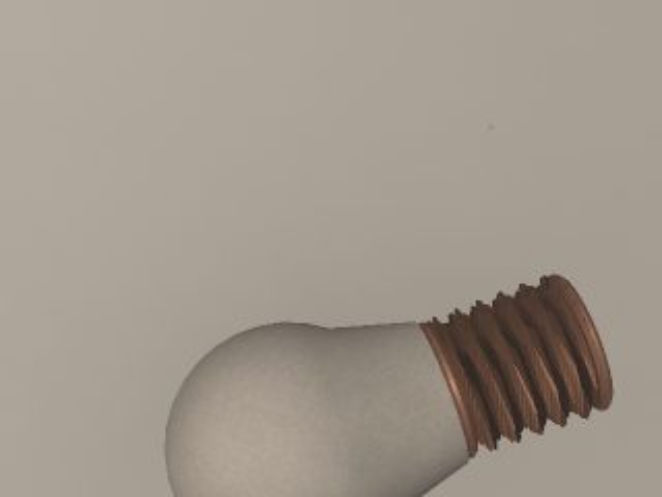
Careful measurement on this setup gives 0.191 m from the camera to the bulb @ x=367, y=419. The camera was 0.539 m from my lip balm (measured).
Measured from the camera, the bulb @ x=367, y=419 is 0.191 m away.
